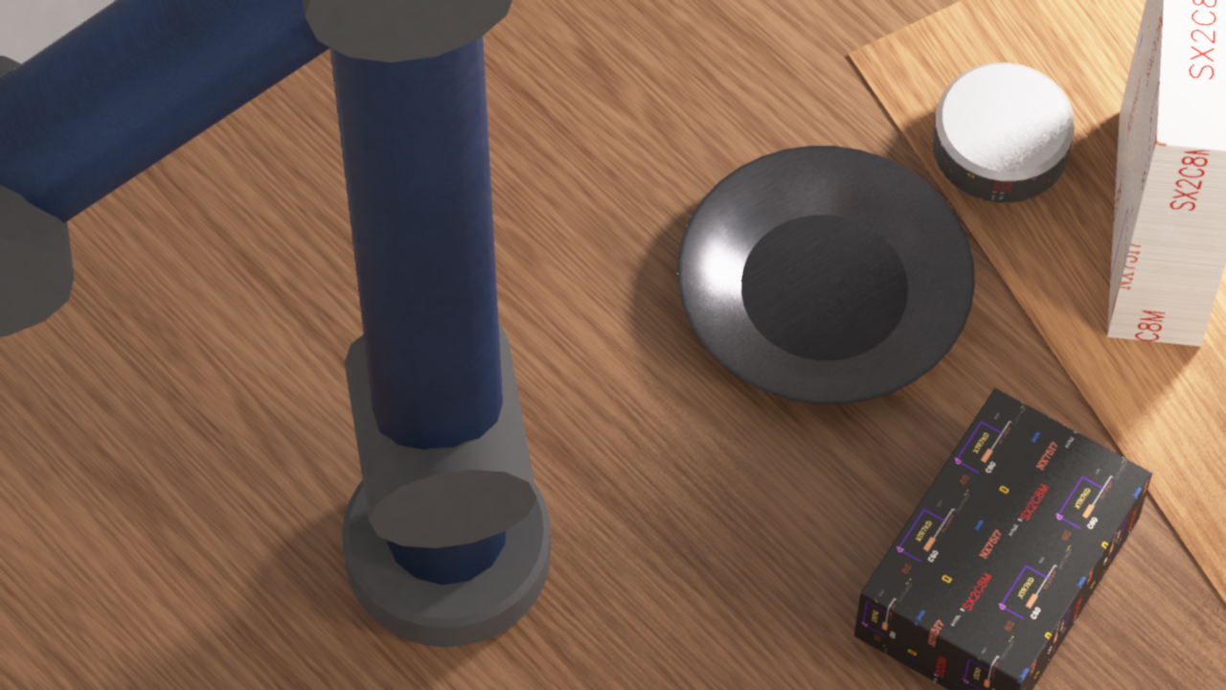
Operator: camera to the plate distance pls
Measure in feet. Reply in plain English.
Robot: Its depth is about 7.7 feet.
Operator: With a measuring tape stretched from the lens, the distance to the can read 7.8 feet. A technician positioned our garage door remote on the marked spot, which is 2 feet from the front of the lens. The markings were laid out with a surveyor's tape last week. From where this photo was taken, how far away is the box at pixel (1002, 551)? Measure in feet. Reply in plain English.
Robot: 7.3 feet.
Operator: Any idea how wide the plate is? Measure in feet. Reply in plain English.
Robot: 0.6 feet wide.
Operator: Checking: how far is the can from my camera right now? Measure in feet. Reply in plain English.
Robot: 7.8 feet.
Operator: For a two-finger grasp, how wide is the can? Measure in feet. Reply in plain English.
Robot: 0.3 feet
